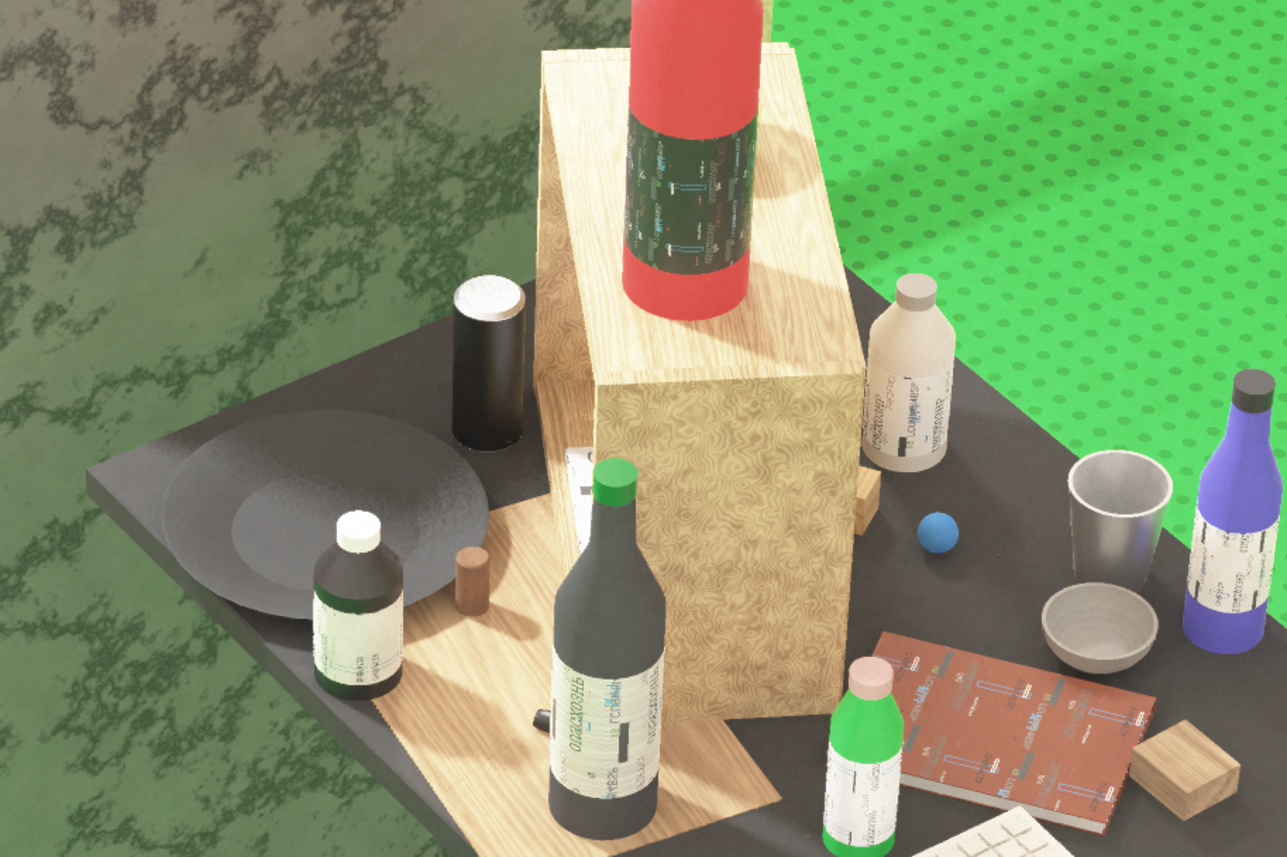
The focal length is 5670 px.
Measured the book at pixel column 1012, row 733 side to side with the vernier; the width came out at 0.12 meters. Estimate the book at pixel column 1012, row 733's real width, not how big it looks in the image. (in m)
0.12 meters.
